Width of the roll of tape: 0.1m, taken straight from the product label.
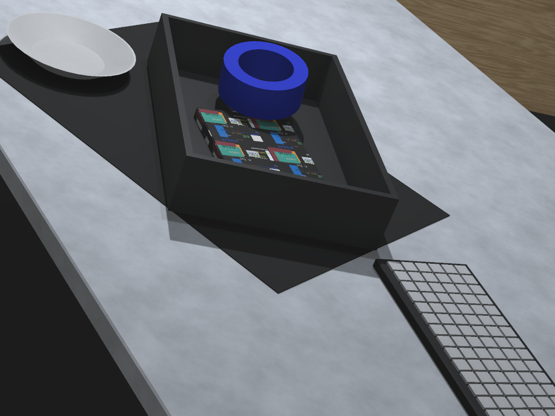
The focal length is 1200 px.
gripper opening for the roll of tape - 0.1m
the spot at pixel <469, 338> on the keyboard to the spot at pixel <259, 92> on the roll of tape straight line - 0.4m
